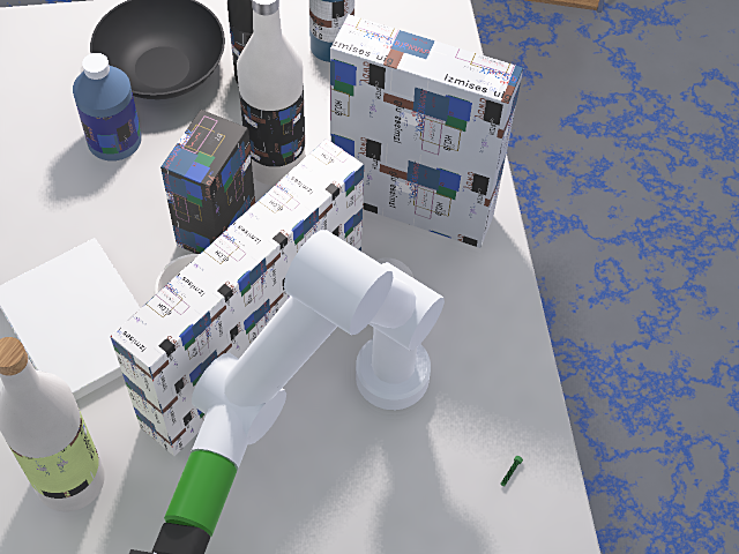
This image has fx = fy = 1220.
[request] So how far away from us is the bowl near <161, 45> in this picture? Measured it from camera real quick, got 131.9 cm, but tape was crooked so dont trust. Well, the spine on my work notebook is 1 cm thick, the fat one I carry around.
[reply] 165.5 cm
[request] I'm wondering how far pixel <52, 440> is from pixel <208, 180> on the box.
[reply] 34.2 cm
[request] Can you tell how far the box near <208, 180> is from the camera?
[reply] 134.7 cm
